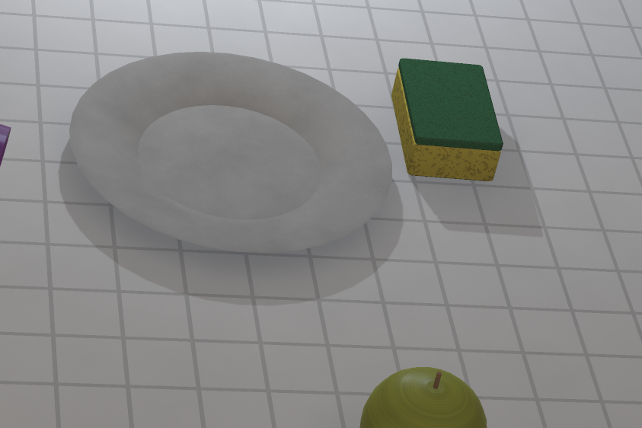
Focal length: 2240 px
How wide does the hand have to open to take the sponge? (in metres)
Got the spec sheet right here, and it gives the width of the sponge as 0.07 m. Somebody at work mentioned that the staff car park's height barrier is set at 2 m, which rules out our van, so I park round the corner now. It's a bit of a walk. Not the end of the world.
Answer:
0.07 m wide.
